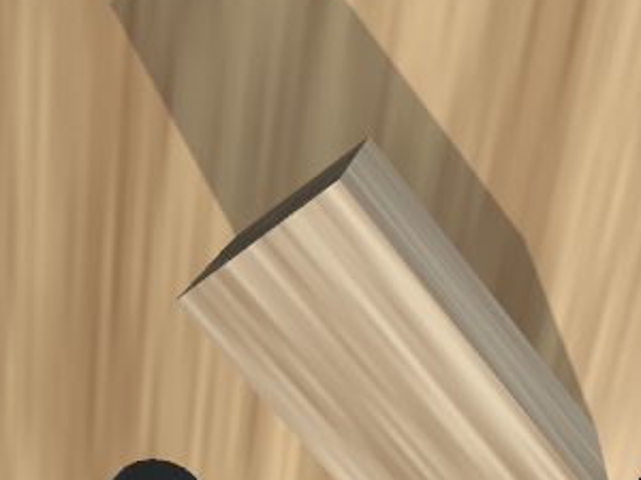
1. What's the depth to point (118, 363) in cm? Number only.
19.4
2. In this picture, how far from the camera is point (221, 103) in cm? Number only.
17.3
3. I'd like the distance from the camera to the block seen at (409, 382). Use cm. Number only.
14.4
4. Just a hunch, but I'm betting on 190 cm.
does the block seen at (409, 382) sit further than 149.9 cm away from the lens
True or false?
false
